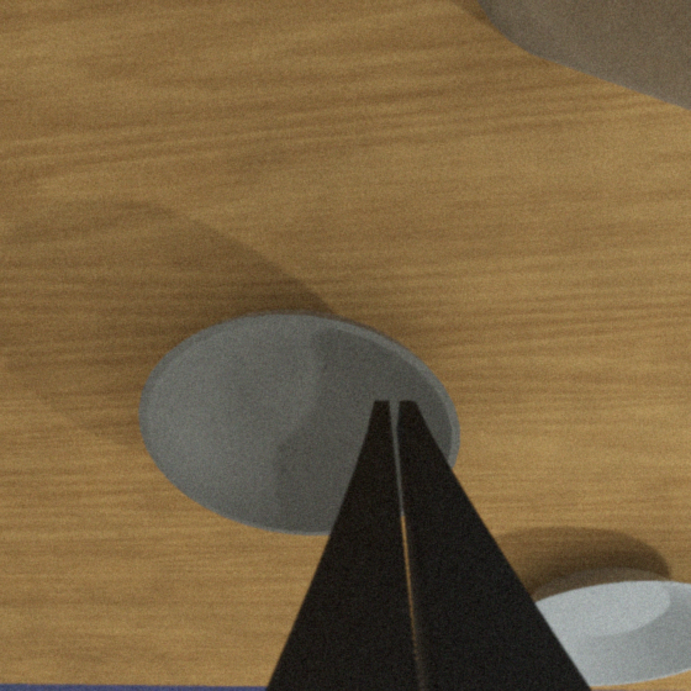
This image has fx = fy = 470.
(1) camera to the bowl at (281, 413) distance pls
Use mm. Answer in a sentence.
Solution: The distance between the lens and the bowl at (281, 413) is 198 mm.
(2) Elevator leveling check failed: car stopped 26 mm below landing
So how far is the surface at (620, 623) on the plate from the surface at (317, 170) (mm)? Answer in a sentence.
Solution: The straight-line distance between the surface at (620, 623) on the plate and the surface at (317, 170) is 335 mm.
